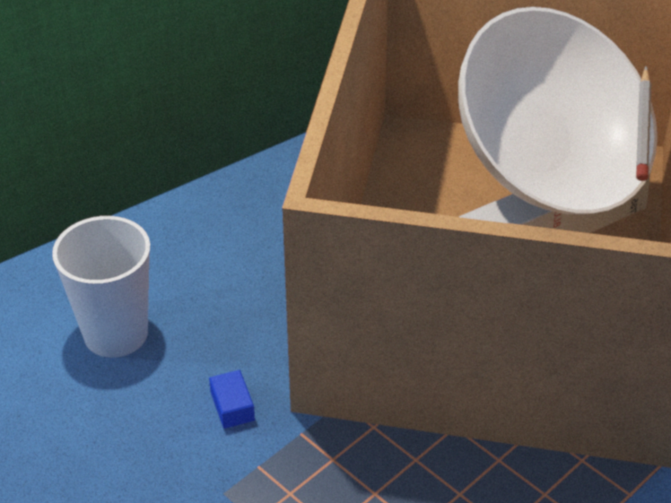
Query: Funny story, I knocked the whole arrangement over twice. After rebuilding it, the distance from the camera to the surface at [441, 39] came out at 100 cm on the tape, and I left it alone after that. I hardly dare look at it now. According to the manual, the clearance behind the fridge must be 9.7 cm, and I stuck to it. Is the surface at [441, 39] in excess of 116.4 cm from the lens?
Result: Nope.
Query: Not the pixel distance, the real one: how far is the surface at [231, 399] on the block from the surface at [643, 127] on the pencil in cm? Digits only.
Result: 31.4
